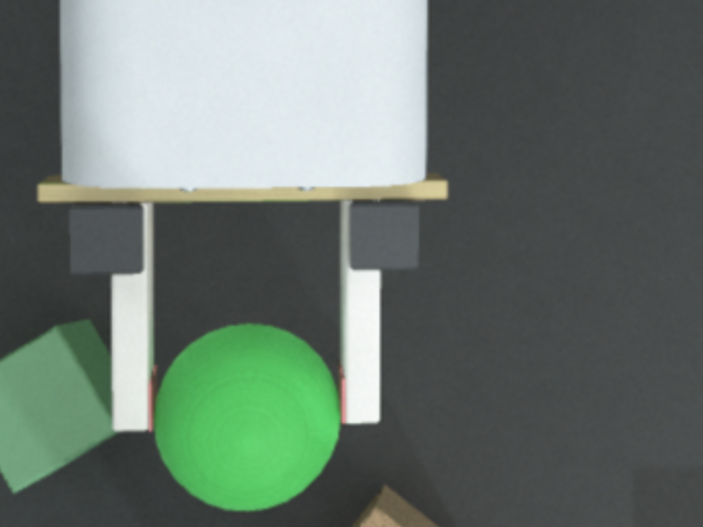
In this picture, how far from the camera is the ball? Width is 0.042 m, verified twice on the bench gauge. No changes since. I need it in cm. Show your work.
Actual size = 4.2 cm (as stated)
Edges: (154, 417), (339, 417)
Size in pixels = 339 - 154 = 185 px
Focal length ≈ 1470 px
Depth = focal length × actual size / size in pixels = 1470 × 4.2 / 185 = 33.4 cm
